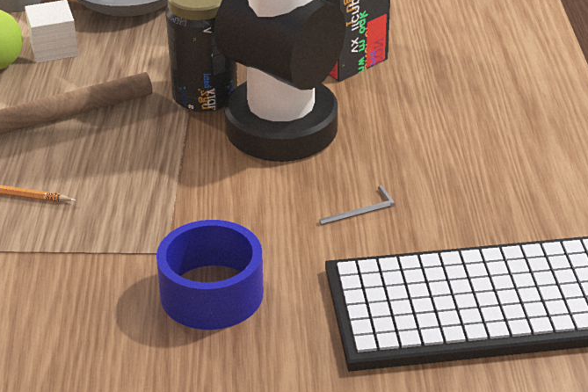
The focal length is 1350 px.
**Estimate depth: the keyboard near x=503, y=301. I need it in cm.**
117.4cm

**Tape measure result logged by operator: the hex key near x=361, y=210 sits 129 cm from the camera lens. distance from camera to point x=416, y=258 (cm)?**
121.6cm

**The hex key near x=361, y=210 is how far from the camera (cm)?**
129cm

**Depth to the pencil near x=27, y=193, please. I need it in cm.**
131cm

